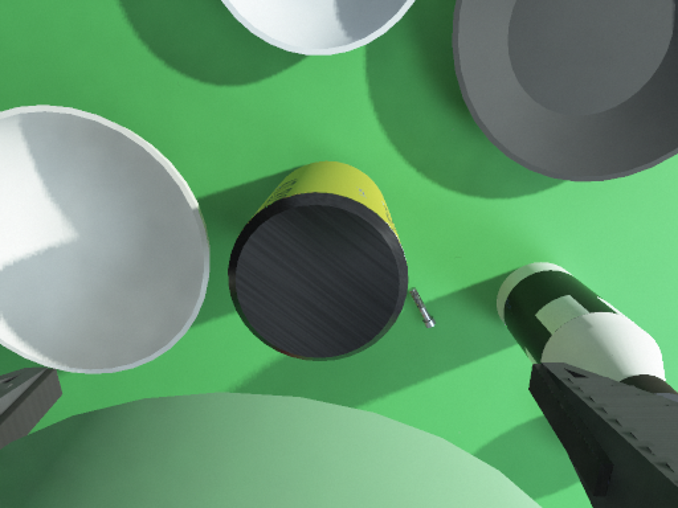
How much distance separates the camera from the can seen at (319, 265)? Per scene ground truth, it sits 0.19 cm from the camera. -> 0.19 cm can't be right. It looks like about 0.186m.
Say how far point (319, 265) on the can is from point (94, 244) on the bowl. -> 0.184m
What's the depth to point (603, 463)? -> 0.076m
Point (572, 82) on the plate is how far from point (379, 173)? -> 0.118m
